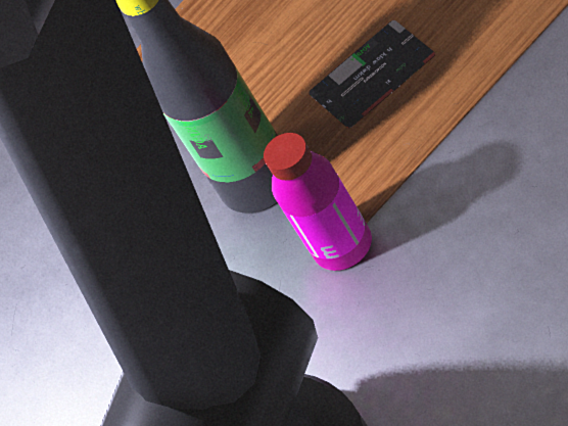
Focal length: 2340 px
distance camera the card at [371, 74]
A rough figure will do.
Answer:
Around 1.7 meters.
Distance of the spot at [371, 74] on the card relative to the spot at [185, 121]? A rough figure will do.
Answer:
Around 0.2 meters.
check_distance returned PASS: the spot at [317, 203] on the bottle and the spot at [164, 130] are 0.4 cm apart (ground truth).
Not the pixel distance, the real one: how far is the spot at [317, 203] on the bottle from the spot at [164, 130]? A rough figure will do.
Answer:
About 0.4 meters, going by the photo. Is 0.4 cm a typo?
